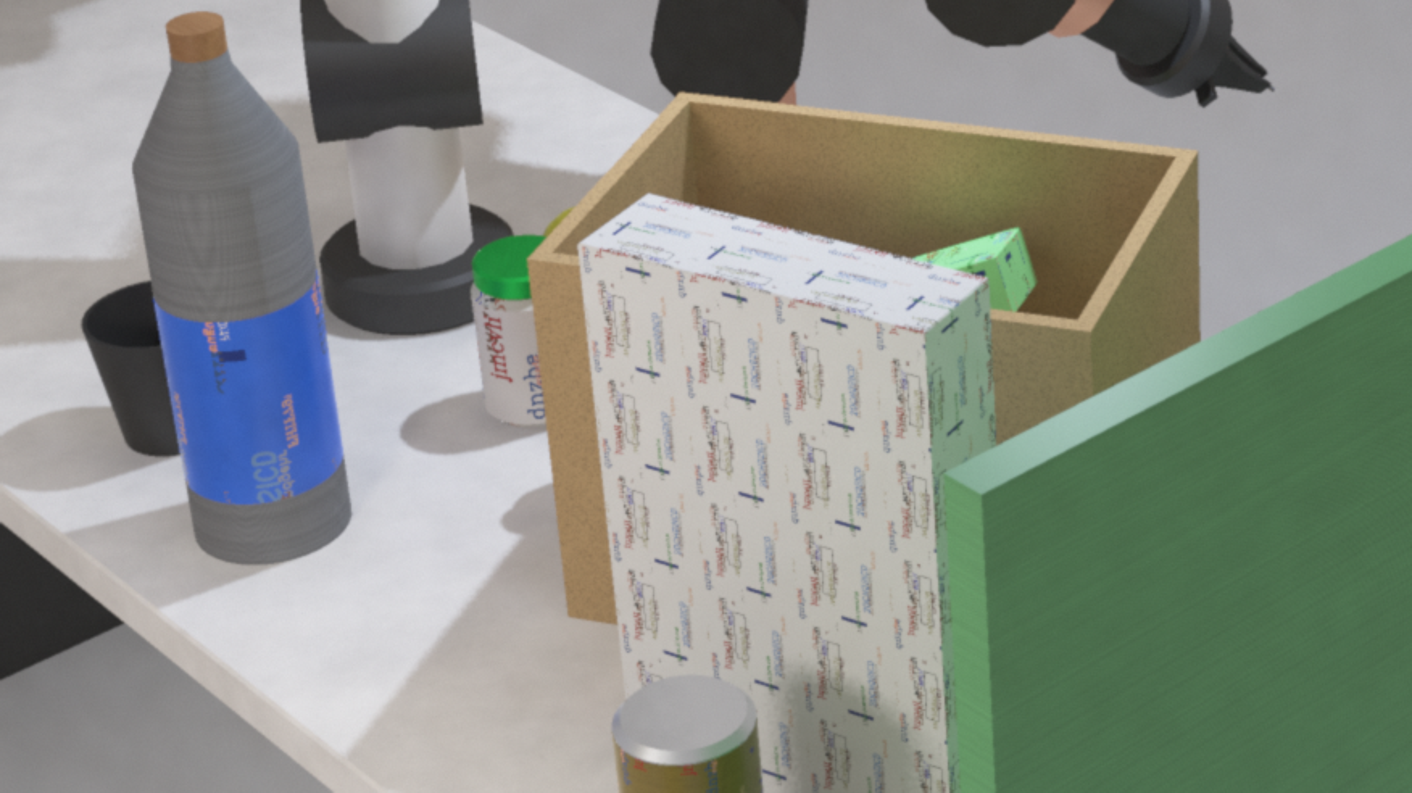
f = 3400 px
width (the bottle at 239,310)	0.09 metres
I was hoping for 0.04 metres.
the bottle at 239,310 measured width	0.09 metres
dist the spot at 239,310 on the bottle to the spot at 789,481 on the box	0.4 metres
